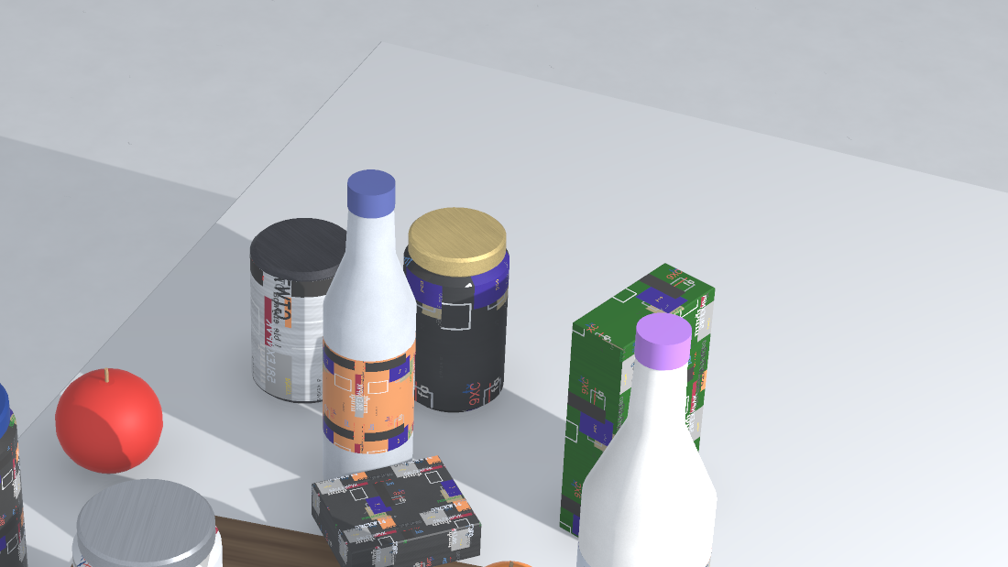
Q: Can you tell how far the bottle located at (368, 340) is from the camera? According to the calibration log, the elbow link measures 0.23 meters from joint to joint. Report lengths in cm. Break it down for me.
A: Real size ≈ 5.9 cm
Opposite edges: (323, 325), (415, 325)
Size in the image = 415 − 323 = 92 px
Focal length ≈ 2890 px
Distance from the camera = focal length × real size / size in the image = 2890 × 5.9 / 92 = 185.3 cm
